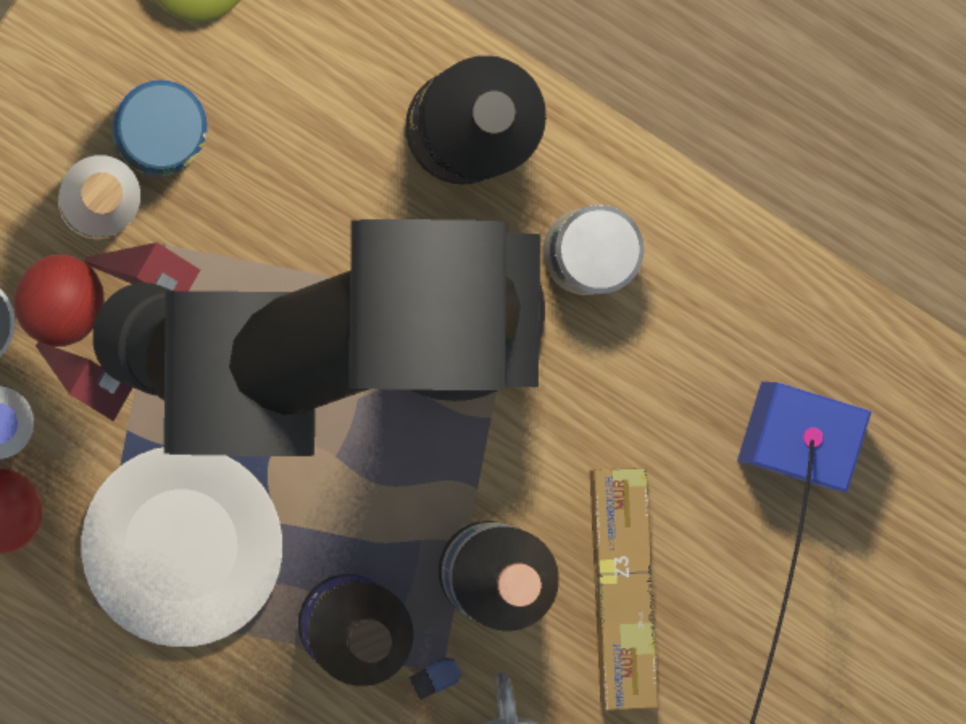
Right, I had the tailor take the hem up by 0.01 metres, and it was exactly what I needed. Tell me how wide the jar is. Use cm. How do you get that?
Distance from the camera ≈ 481.3 cm
Endpoints: (124, 162), (193, 93)
Span in pixels = √((193 − 124)² + (162 − 93)²) = 98 px
Focal length ≈ 6480 px
Actual span = distance from the camera × span in pixels / focal length = 481.3 × 98 / 6480 = 7.3 cm
